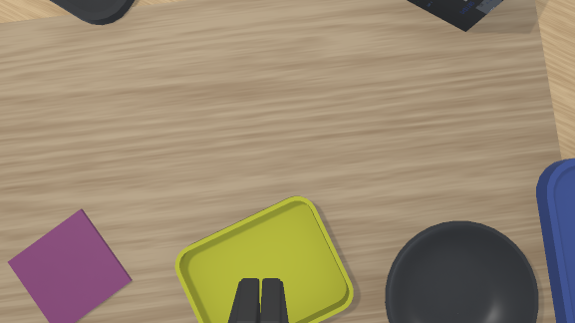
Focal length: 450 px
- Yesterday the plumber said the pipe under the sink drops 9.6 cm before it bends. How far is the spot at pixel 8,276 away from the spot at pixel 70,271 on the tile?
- 5.2 cm.
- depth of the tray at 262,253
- 35.9 cm.
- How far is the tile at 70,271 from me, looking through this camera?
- 35.5 cm.
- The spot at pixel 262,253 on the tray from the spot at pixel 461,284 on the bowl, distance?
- 16.1 cm.
